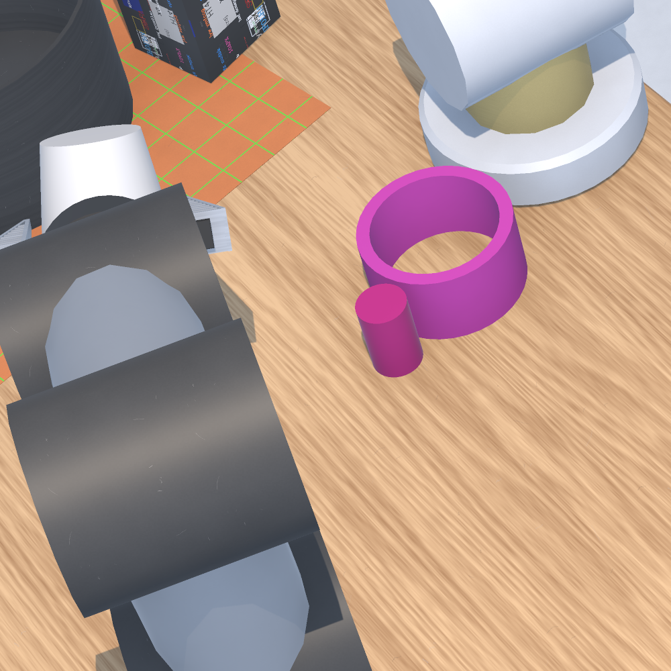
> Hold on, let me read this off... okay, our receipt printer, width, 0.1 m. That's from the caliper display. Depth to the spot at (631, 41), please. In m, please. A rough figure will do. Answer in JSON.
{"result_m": 3}
